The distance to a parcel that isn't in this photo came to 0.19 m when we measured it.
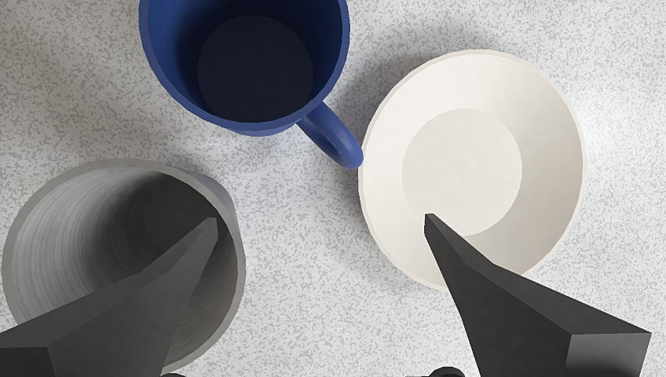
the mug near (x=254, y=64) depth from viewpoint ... 0.25 m
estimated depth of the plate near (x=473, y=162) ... 0.28 m
